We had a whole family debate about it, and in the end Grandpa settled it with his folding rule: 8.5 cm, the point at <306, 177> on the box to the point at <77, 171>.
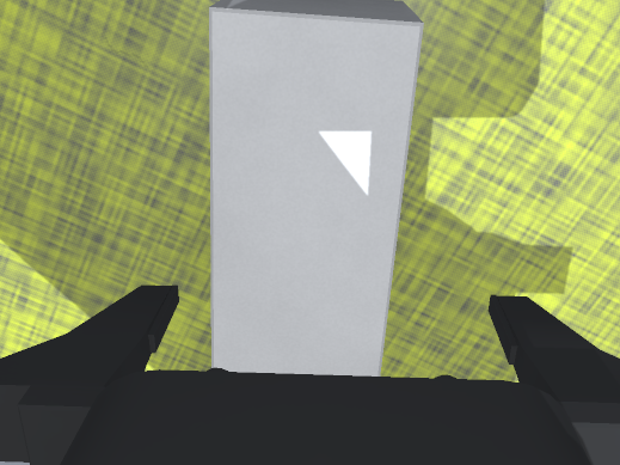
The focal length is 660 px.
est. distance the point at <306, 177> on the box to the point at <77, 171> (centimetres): 8.5
